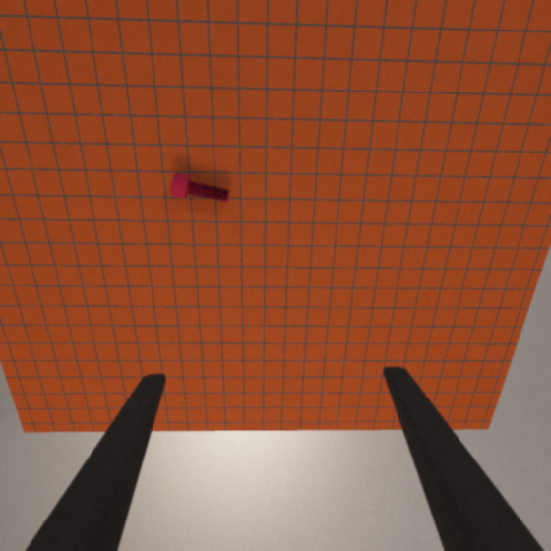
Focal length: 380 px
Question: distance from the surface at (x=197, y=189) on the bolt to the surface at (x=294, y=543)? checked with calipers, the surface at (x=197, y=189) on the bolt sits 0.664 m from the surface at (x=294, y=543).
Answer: Straight line: 0.664 m.

